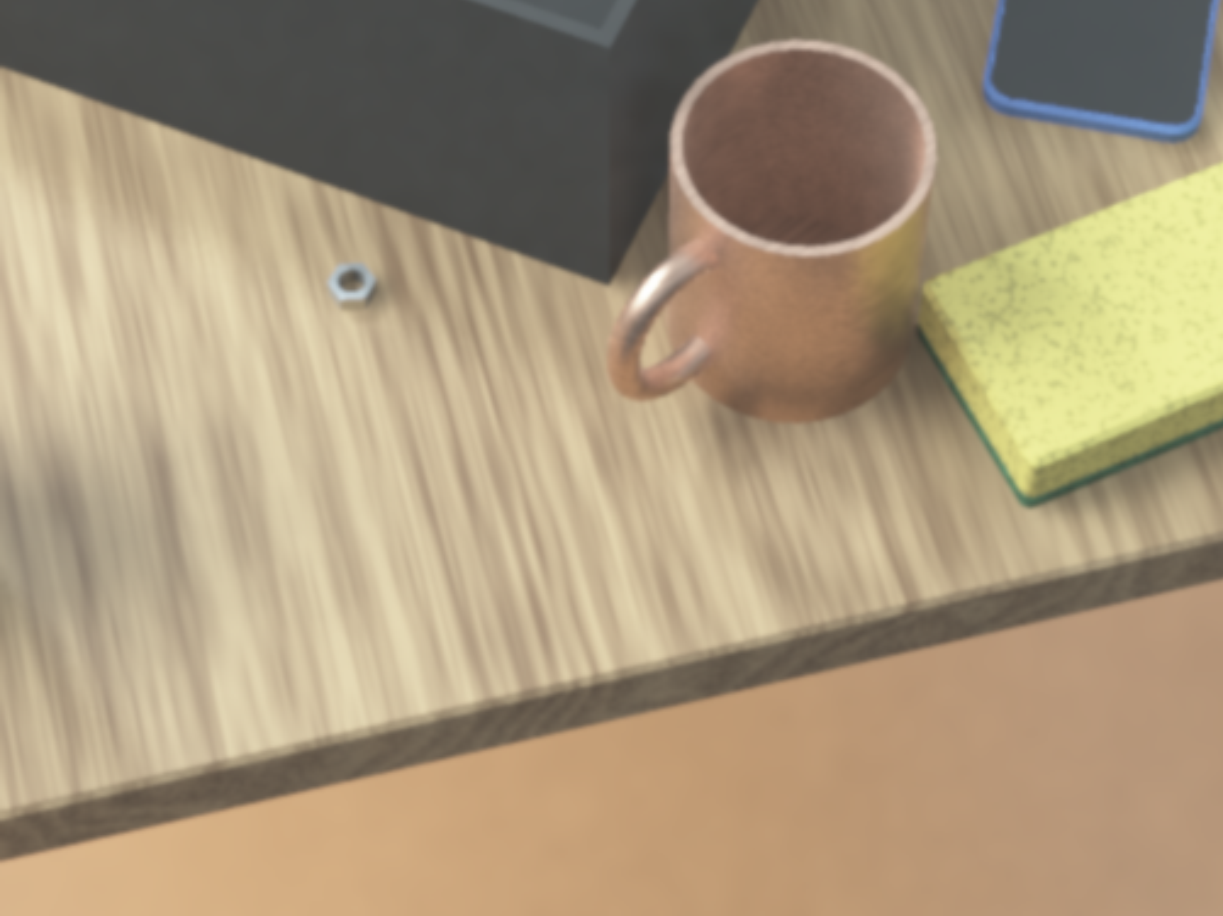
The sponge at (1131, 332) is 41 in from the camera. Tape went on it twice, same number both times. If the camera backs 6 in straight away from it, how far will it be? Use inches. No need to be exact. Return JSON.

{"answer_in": 47}

